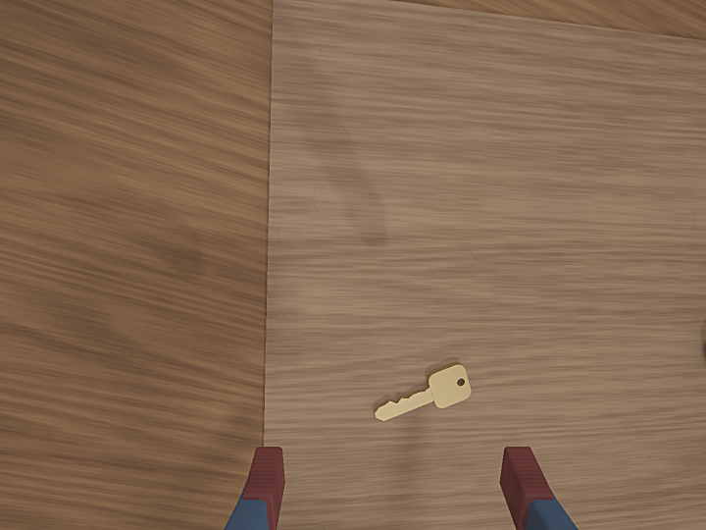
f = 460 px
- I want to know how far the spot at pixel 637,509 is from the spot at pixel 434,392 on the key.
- 151 mm
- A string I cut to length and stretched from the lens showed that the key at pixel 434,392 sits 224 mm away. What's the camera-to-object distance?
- 224 mm
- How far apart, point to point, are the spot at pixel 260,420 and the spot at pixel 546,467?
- 155 mm
